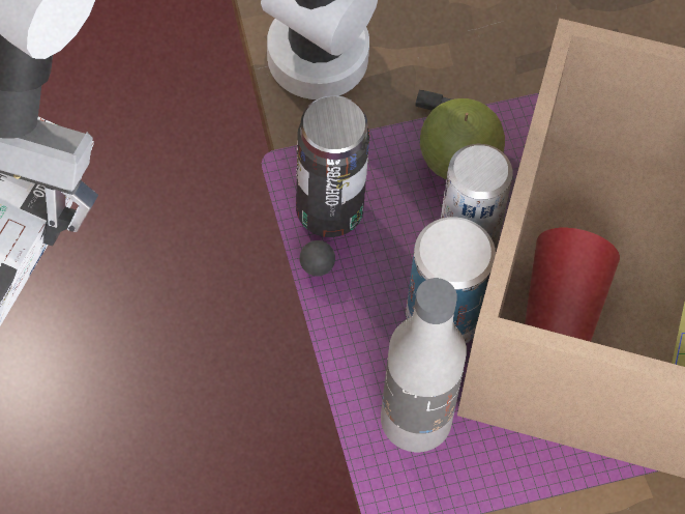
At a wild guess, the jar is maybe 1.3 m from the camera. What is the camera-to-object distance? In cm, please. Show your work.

Real size ≈ 5.8 cm
Opposite edges: (297, 165), (367, 167)
Size in pixels = √((367 - 297)² + (167 - 165)²) = 70 px
Focal length ≈ 1890 px
Distance from the camera = focal length · real size / size in pixels = 1890 · 5.8 / 70 = 156.6 cm
